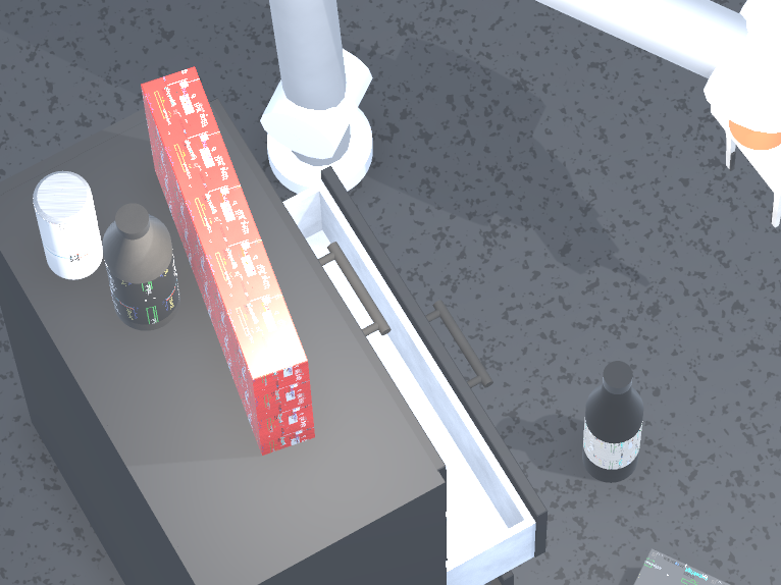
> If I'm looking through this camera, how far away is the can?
~359 centimeters.
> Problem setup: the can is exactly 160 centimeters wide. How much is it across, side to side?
It looks closer to 5 centimeters, so I'd double-check that 160 centimeters.
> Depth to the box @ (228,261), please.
~351 centimeters.
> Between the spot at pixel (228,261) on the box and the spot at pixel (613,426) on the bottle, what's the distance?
~70 centimeters.
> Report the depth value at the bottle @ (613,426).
~408 centimeters.
